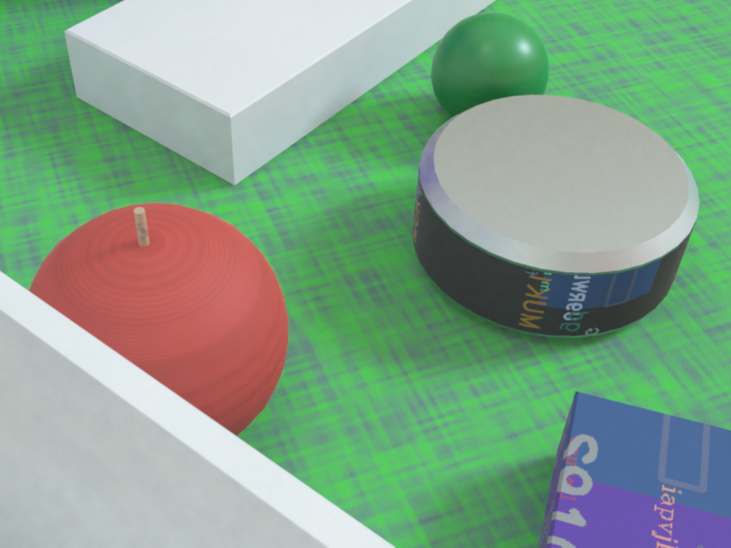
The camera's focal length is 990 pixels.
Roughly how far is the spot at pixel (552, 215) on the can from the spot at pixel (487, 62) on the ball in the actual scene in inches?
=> 3.2 inches.
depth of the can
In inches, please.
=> 11.3 inches.
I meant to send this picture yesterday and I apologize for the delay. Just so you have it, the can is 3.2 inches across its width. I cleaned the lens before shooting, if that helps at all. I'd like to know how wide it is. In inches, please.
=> 3.2 inches.
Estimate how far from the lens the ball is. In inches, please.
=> 13.7 inches.
